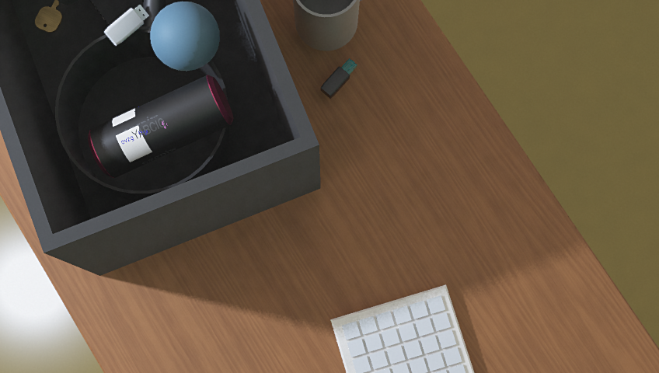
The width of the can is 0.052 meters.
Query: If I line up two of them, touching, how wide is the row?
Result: 0.104 meters.
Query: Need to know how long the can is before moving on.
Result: 0.137 meters.
